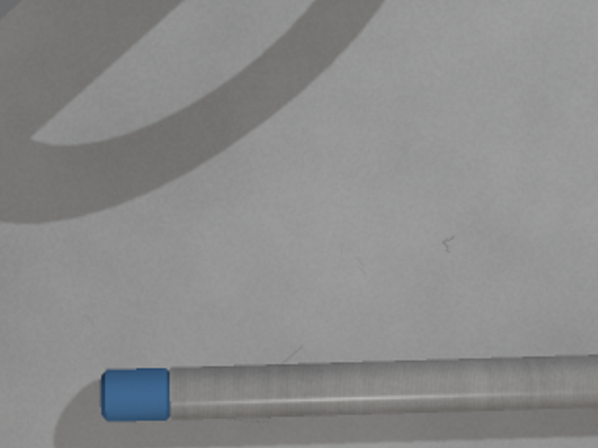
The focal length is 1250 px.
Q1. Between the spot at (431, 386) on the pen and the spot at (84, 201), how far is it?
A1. 77 millimeters.

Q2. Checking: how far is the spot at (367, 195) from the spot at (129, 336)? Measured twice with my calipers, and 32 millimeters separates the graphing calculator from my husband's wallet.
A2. 55 millimeters.

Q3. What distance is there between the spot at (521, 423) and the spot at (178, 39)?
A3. 103 millimeters.

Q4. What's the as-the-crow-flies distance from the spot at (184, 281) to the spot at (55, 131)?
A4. 39 millimeters.

